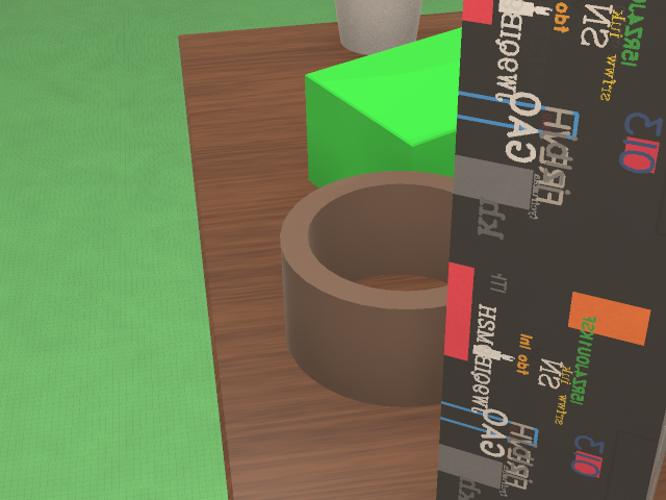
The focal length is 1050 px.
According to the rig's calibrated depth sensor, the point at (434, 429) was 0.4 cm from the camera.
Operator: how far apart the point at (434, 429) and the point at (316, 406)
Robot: 0.047 metres
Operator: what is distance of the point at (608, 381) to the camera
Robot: 0.256 metres
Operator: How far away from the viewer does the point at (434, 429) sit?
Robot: That 0.4 cm doesn't fit this picture. I'd estimate 0.395 metres.
